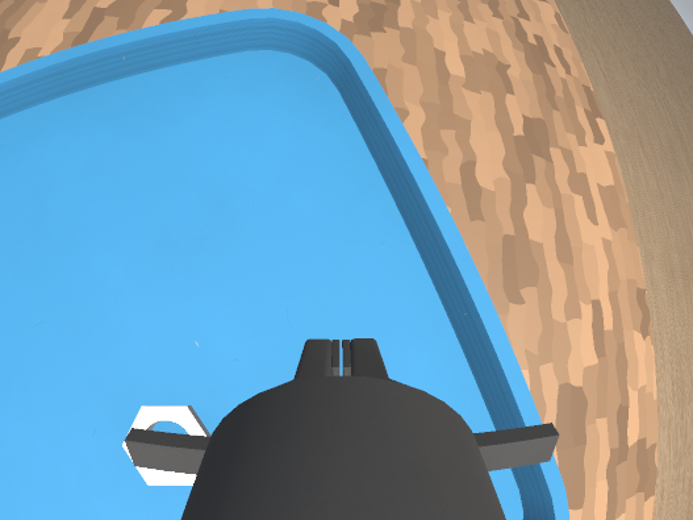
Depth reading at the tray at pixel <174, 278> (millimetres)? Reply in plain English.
Around 144 mm.
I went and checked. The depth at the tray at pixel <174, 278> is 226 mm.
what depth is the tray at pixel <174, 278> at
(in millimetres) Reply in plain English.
That's given as 226 mm.
